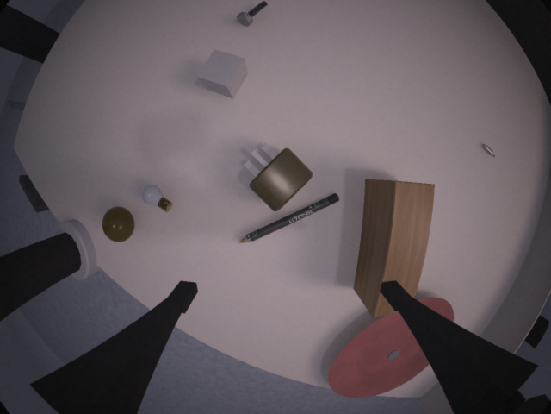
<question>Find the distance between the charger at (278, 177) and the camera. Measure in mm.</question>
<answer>161 millimeters</answer>
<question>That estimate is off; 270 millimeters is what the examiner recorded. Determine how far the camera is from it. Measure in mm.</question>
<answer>270 millimeters</answer>
